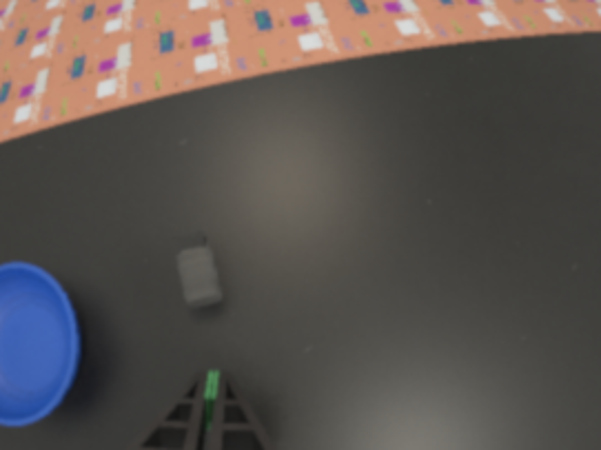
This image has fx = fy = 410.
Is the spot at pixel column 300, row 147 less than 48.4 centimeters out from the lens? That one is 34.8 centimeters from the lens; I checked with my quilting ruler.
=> Yep.
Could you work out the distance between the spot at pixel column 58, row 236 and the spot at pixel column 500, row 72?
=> 46.6 centimeters
